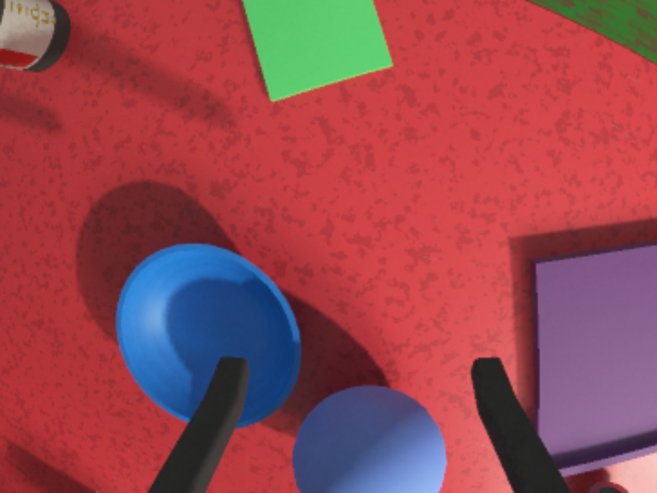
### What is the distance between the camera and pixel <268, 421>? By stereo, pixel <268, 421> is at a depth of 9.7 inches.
9.7 inches

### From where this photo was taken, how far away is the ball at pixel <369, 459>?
6.8 inches

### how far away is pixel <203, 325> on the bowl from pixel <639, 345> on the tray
9.2 inches

